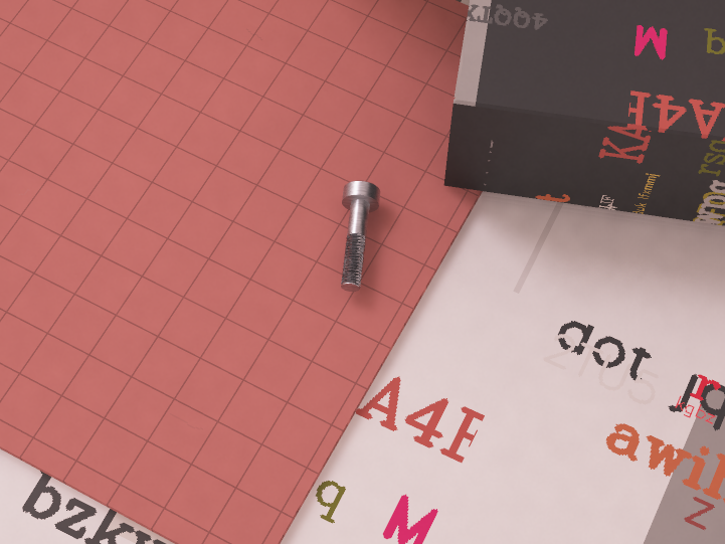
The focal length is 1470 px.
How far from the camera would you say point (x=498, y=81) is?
about 0.416m

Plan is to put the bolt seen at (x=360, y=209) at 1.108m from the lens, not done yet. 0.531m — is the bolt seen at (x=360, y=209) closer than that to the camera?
yes

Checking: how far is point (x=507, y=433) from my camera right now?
about 0.423m

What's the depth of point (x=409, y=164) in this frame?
about 0.46m

